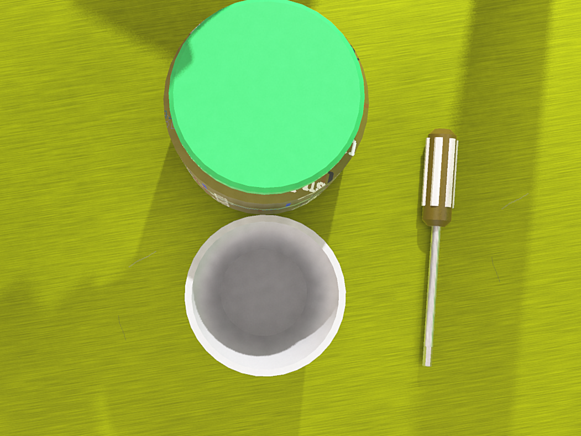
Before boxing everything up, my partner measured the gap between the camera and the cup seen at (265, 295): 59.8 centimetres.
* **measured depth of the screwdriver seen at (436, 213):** 59.1 centimetres
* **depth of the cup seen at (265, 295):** 59.8 centimetres
